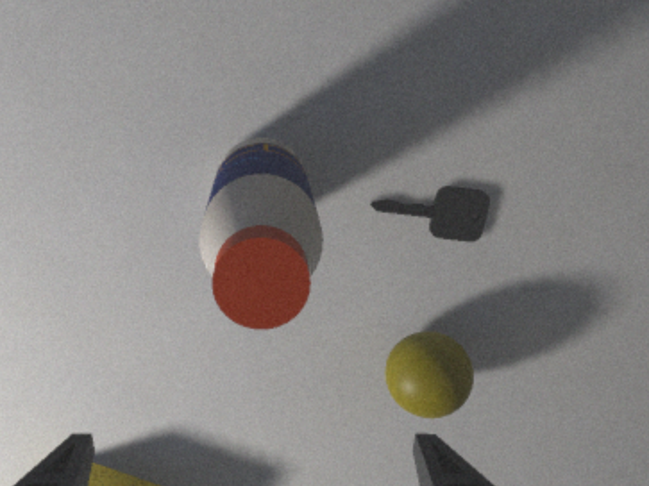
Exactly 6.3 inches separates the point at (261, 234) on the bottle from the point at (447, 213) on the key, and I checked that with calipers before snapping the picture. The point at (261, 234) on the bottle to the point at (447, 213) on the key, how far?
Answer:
6.3 inches
